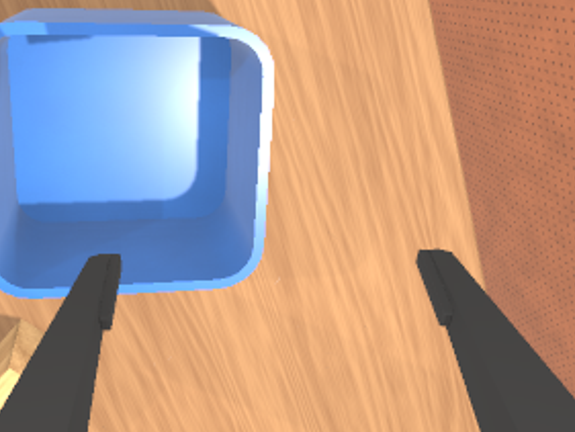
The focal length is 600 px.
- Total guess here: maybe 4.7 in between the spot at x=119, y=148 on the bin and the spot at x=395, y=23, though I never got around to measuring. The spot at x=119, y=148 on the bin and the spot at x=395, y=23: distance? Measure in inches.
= 6.3
